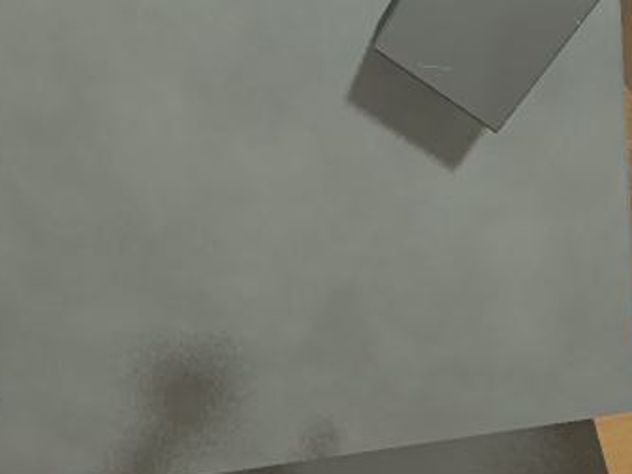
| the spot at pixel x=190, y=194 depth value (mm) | 300 |
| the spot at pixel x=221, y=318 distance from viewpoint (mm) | 333 |
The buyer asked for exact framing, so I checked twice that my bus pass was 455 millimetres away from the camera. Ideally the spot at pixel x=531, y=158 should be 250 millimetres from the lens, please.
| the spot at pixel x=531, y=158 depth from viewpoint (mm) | 266 |
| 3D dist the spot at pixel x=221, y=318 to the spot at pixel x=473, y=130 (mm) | 155 |
